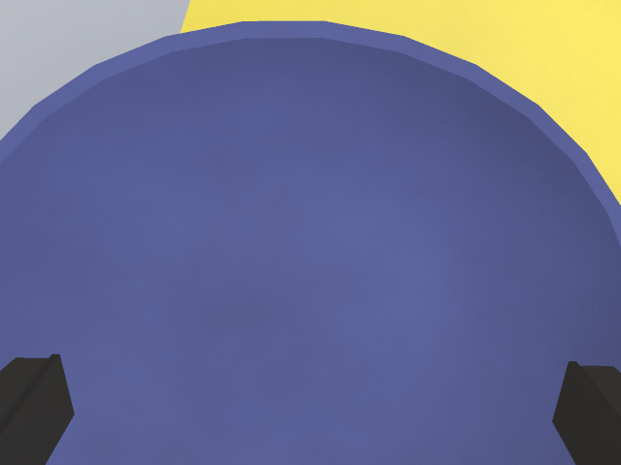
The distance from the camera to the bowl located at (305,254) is 6 inches.
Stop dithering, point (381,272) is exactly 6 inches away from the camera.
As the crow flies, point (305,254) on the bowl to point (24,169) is 3 inches.
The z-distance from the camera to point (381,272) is 6 inches.
